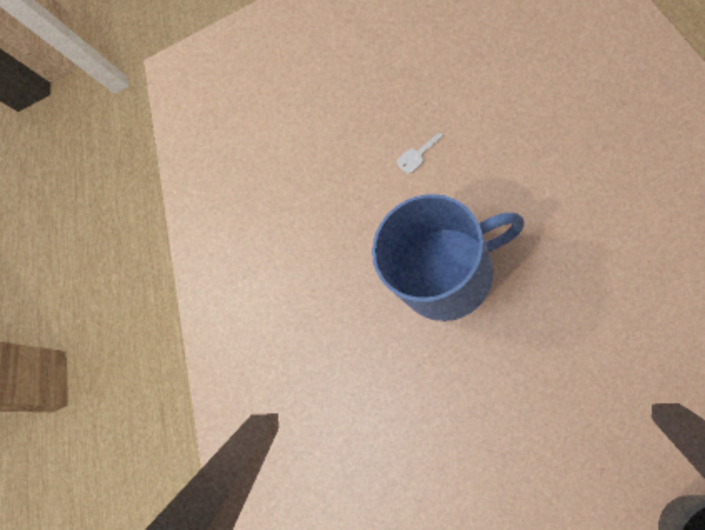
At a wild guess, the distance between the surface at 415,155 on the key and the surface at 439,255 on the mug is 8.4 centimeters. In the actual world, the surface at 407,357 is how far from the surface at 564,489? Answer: 16.2 centimeters
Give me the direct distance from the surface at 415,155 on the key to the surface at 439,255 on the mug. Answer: 11.6 centimeters
